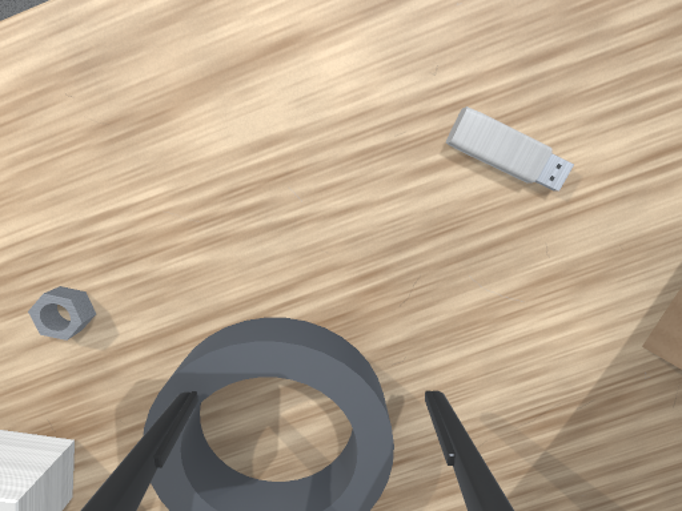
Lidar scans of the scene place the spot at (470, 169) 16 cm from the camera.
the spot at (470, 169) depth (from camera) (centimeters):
16
